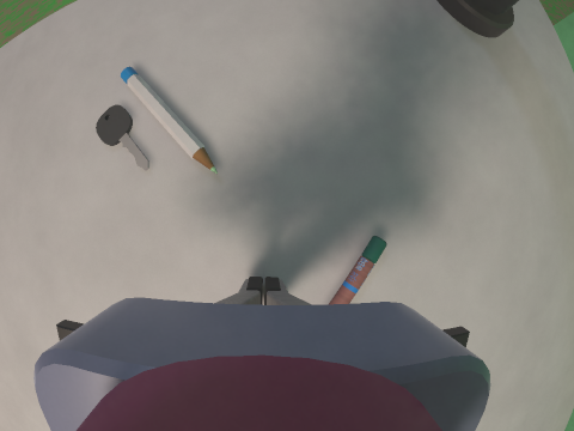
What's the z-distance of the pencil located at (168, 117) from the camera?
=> 0.144 metres
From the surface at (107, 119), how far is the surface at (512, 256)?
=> 0.304 metres
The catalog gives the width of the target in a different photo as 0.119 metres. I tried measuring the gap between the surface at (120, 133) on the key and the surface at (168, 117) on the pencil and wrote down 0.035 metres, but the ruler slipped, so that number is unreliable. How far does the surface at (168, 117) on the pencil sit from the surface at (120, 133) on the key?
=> 0.036 metres
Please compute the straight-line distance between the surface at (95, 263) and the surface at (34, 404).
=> 0.183 metres
